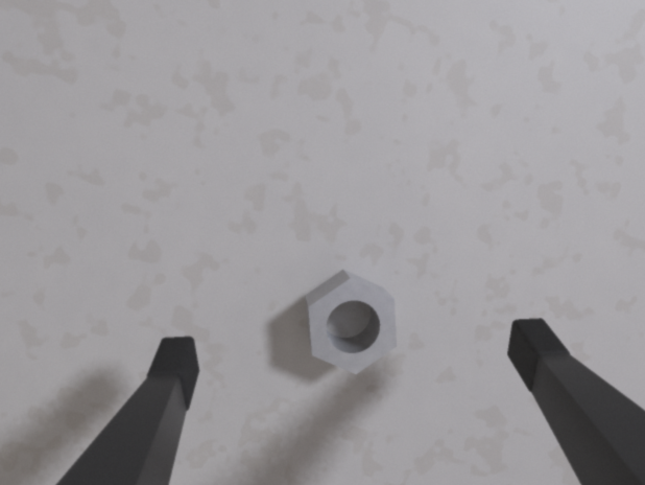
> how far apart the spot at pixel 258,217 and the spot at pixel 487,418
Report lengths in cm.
Roughly 10.4 cm
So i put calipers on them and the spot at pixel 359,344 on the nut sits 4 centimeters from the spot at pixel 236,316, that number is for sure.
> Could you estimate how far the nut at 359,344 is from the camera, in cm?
Roughly 15.5 cm
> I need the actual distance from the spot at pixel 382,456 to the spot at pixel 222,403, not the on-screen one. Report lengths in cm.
Roughly 5.8 cm
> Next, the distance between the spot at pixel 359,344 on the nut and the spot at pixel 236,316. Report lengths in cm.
4 cm
